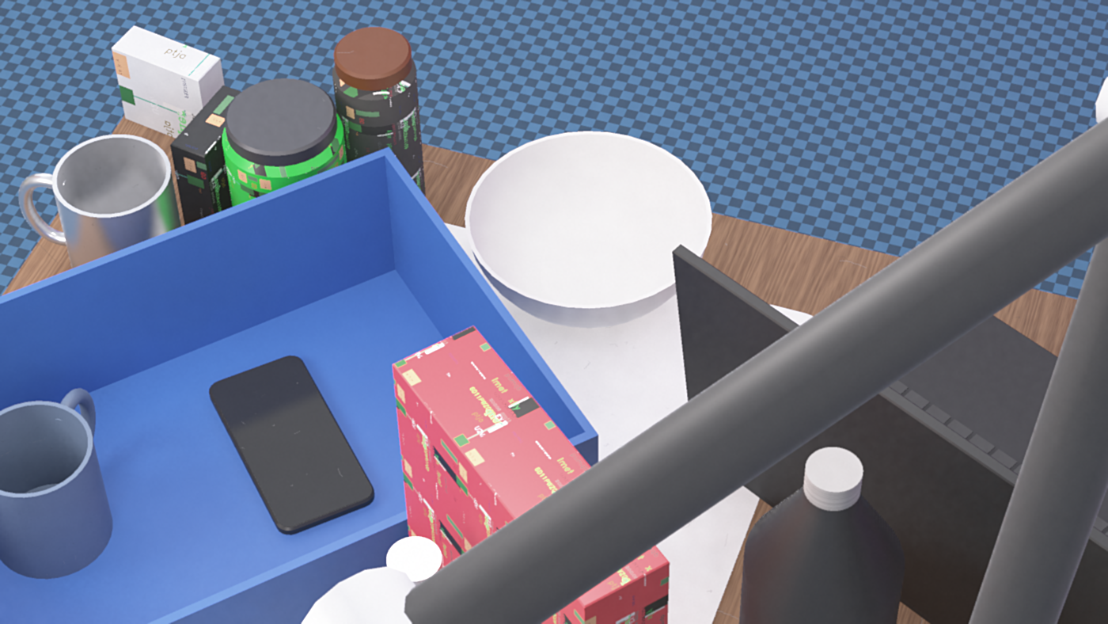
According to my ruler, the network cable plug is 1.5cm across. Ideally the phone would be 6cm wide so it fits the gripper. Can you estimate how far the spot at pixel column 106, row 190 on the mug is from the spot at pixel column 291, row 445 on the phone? approximately 26cm
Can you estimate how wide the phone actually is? approximately 7cm
